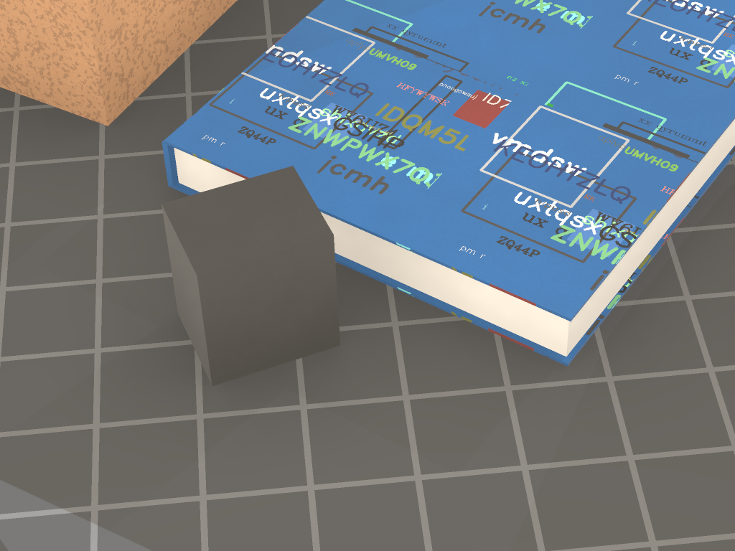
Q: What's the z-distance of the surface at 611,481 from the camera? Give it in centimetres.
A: The distance from the camera to the surface at 611,481 is 43.1cm.
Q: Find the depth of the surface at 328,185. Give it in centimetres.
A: Measured from the camera, the surface at 328,185 is 48.5cm away.
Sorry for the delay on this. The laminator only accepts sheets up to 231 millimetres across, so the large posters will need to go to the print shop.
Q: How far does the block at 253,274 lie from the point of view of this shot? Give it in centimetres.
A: The range from the camera to the block at 253,274 is 43.6cm.
